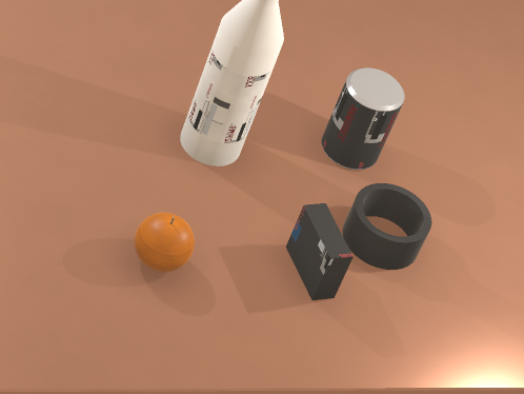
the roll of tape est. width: 0.09 metres
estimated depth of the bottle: 2.4 metres
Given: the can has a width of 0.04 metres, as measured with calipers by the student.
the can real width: 0.04 metres
